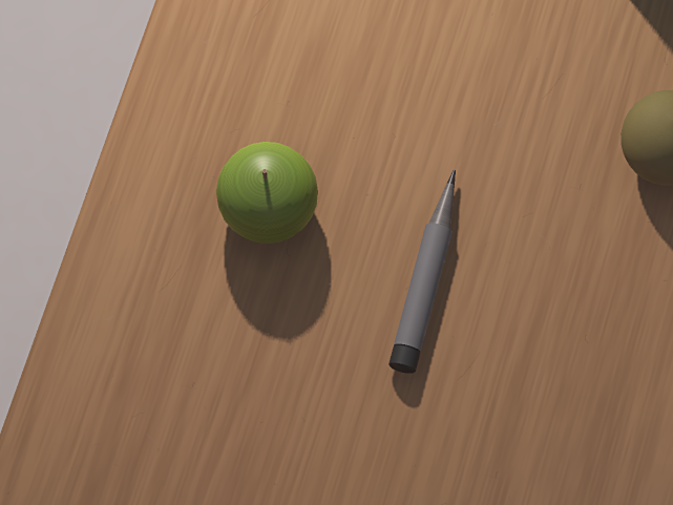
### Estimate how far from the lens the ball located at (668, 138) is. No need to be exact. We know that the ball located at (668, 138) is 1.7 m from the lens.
1.7 m

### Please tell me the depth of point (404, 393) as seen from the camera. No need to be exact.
1.7 m

